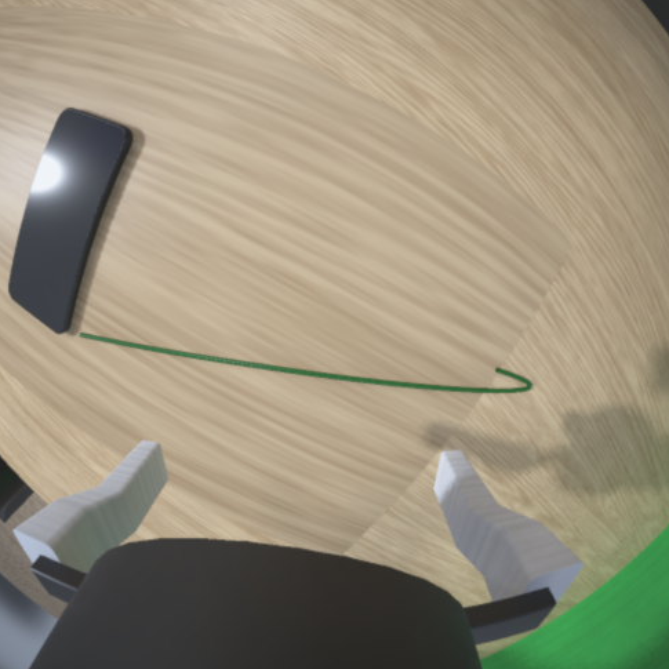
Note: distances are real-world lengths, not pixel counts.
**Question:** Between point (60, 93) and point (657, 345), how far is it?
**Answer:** 19.6 in.

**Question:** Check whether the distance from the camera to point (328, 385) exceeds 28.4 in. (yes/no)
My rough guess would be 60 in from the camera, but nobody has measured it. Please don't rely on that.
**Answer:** No.

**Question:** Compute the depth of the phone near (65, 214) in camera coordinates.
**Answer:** 6.5 in.

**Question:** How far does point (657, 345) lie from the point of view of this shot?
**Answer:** 7.9 in.

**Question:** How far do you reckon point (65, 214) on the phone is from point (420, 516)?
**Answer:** 13 in.

